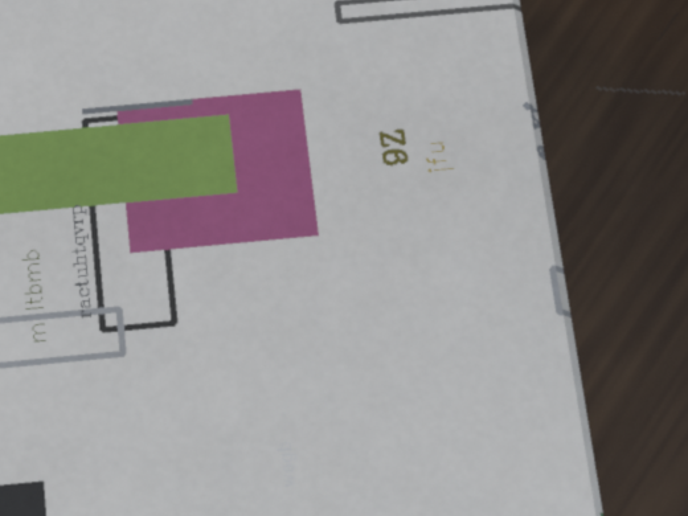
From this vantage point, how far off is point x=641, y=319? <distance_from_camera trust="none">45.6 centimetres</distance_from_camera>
33.3 centimetres.
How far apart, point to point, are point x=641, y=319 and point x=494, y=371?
8.2 centimetres.
